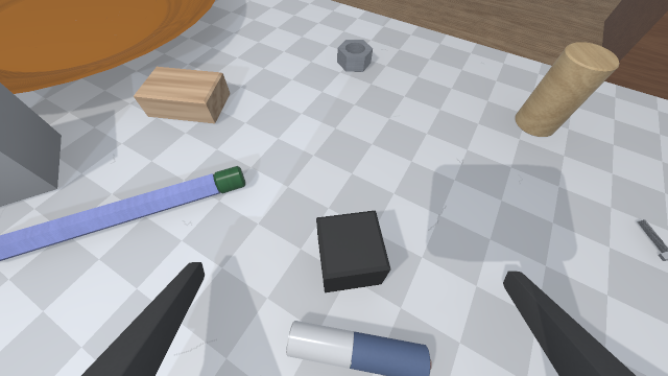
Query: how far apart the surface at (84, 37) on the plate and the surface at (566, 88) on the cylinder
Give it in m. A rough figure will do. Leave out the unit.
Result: 0.29
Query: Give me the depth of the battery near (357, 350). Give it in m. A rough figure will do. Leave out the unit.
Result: 0.08
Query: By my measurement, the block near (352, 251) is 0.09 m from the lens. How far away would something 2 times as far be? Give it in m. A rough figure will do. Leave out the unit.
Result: 0.18
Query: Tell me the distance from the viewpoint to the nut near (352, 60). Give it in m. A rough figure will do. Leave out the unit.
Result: 0.17
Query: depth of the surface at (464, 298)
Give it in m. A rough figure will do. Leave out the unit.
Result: 0.1
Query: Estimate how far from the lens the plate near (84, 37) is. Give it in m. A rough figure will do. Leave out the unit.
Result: 0.19
